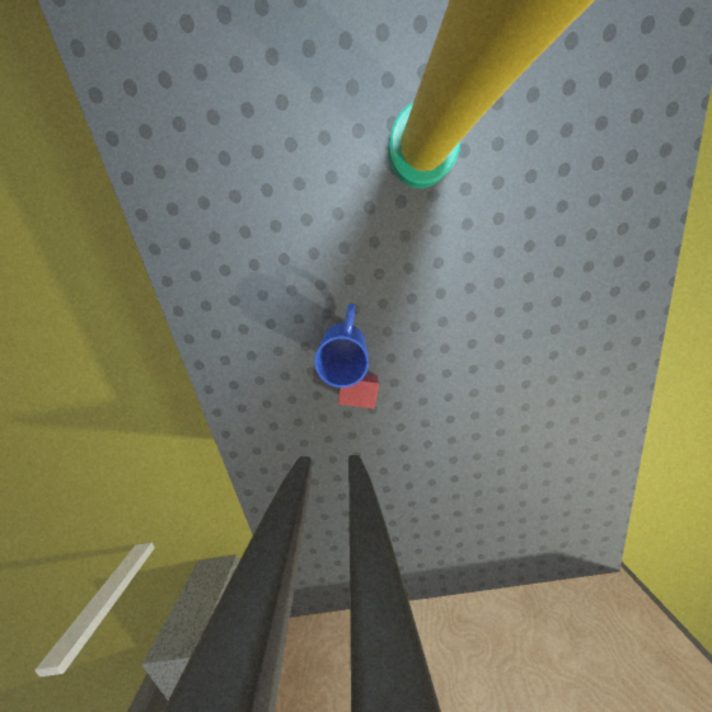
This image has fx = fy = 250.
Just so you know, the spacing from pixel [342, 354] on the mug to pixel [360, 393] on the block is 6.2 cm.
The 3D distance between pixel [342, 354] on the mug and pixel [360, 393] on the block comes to 6.2 cm.
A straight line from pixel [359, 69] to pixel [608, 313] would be 44.2 cm long.
